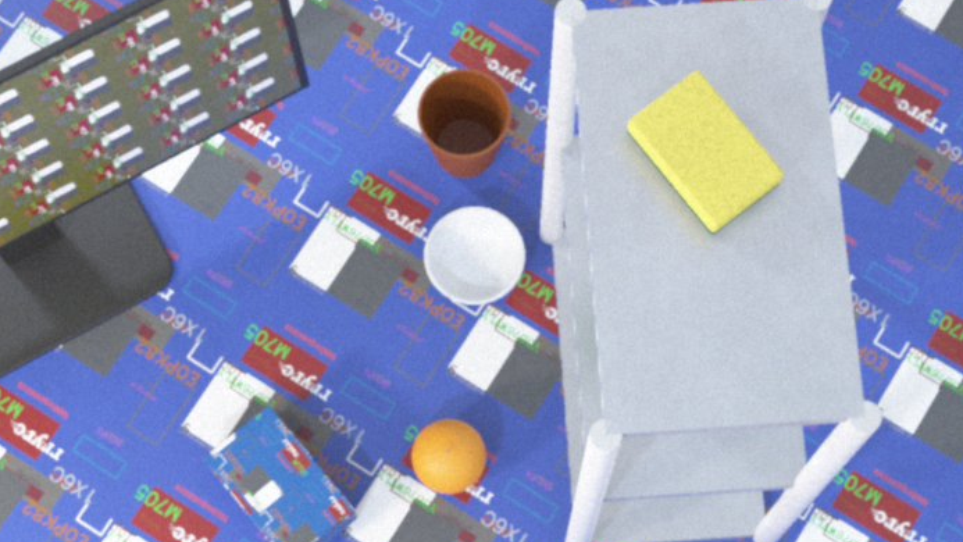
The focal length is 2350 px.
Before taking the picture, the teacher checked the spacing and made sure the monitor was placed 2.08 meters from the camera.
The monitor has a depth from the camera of 2.08 meters.
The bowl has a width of 0.09 meters.
